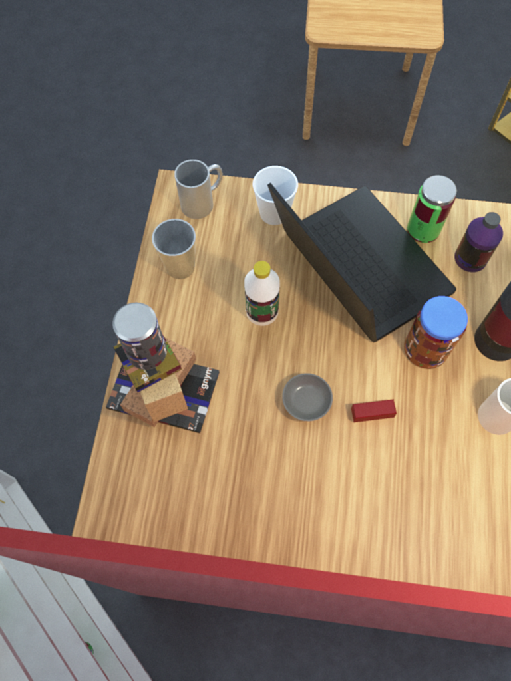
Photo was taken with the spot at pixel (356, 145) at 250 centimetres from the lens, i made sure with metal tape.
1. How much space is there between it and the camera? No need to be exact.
The camera is 250 centimetres from the spot at pixel (356, 145).
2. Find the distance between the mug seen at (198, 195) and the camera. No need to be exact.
134 centimetres from the camera.
